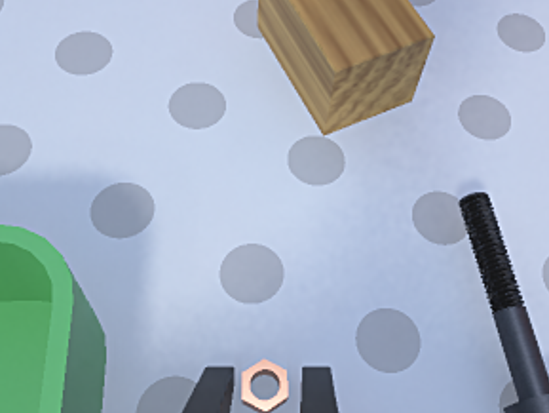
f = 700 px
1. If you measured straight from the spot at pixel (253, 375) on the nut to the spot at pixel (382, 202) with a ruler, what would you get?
I get 2.2 inches.
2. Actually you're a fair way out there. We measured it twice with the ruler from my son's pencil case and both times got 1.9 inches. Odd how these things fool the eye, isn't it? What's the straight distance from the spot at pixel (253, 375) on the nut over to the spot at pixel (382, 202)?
No need to estimate: it's 1.9 inches.
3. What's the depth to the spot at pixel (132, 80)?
It's 6.6 inches away.
